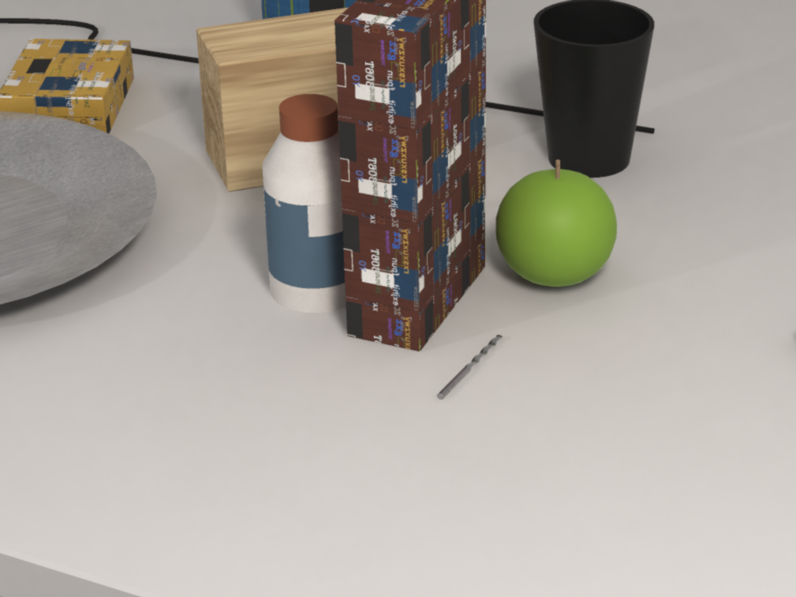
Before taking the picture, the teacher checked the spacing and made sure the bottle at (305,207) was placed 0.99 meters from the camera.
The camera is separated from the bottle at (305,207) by 0.99 meters.
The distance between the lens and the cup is 1.12 meters.
